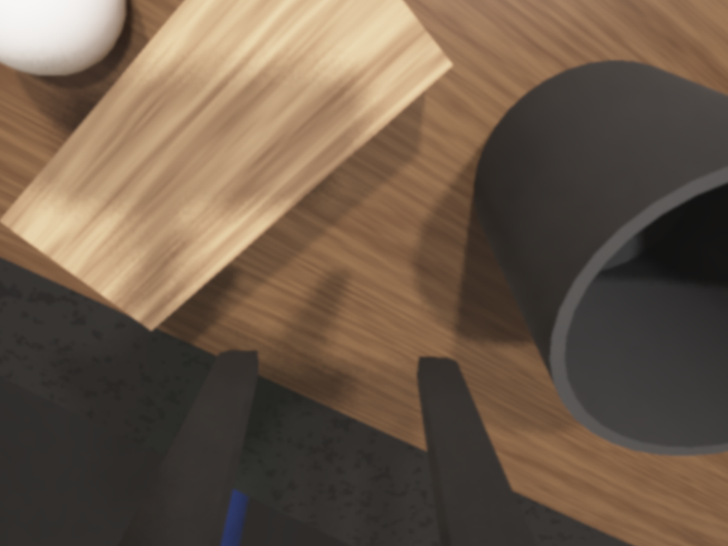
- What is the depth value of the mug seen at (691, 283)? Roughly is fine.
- about 17 cm
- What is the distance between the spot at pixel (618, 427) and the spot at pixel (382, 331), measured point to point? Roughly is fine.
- about 10 cm
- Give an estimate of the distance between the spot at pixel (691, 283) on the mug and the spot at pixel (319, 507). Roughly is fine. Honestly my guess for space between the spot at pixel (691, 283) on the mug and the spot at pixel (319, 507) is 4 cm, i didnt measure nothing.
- about 20 cm
